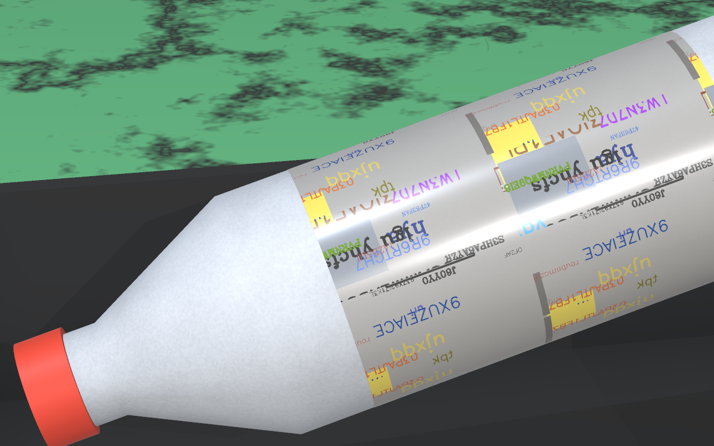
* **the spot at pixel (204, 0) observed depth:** 109.2 cm.
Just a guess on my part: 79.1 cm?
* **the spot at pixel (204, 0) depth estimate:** 109.2 cm.
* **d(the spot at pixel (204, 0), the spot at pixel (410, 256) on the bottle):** 60.2 cm.
